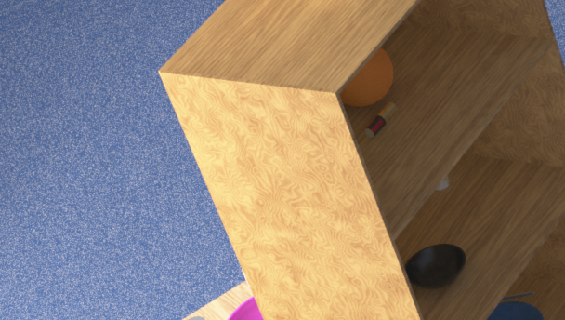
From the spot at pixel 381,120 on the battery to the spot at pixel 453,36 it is 18 cm.
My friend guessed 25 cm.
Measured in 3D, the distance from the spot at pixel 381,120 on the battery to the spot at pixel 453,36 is 18 cm.
